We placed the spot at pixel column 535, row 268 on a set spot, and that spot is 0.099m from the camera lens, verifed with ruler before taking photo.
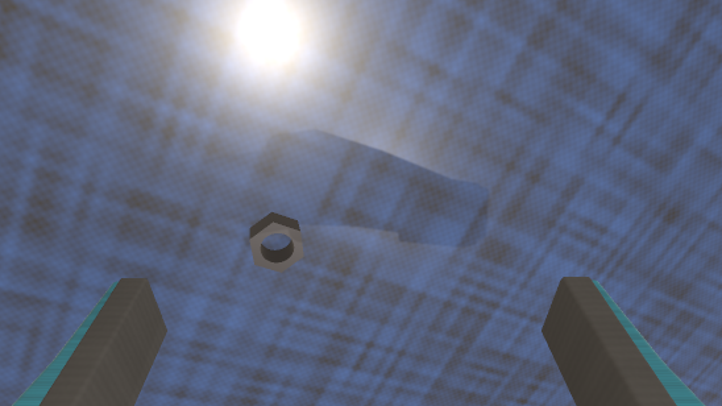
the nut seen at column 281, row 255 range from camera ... 0.079m
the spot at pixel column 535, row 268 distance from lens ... 0.099m
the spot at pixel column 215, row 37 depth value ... 0.065m
